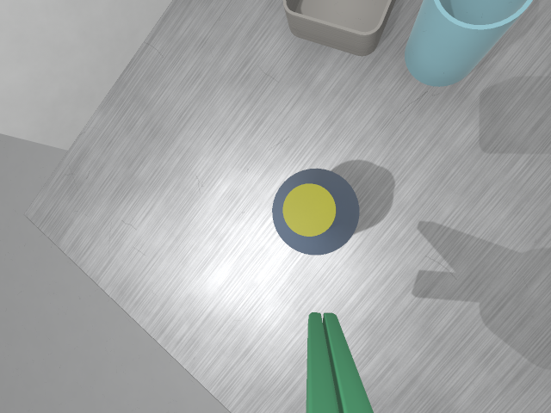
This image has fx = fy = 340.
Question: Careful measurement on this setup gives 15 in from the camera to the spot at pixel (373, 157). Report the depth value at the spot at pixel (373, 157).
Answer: The depth is 15 in.

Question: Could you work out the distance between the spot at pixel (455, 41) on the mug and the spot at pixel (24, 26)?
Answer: 26.1 in

